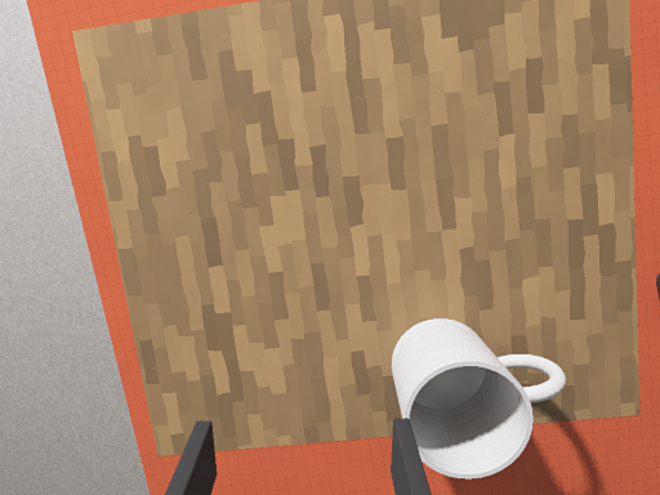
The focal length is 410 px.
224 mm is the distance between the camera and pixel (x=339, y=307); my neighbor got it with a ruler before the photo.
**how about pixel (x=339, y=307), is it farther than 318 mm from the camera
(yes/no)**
No.

